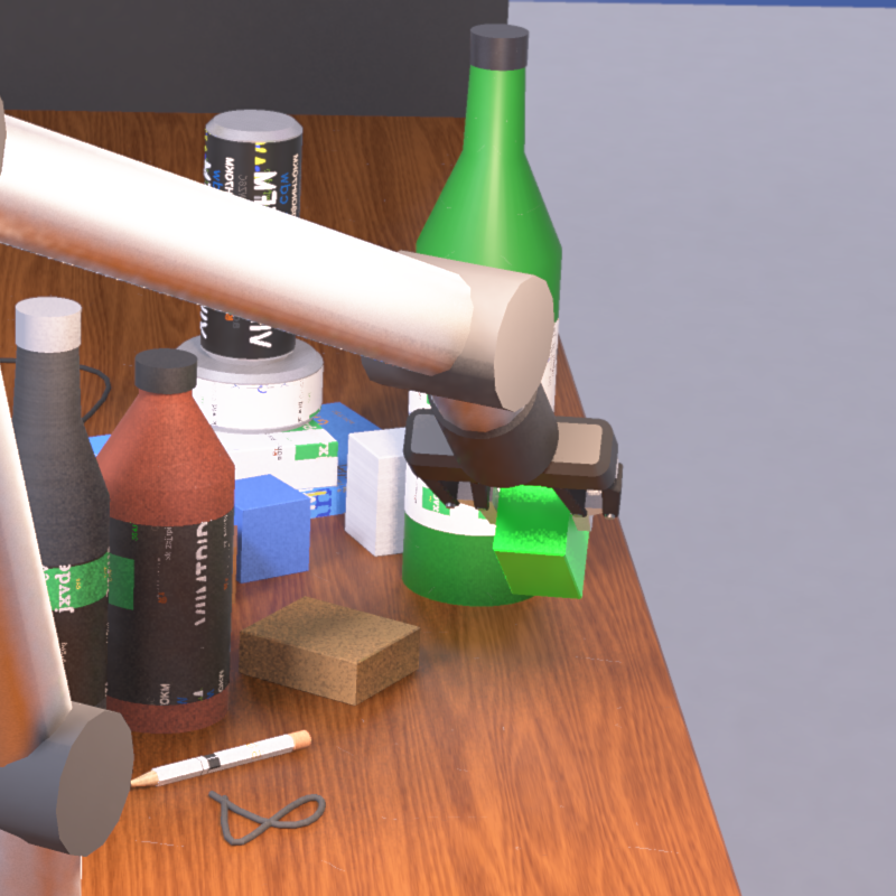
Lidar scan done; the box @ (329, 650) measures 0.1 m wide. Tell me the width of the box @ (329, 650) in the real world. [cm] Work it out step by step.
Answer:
Physical size = 10.0 cm (your figure)
Answer: 10.0 cm
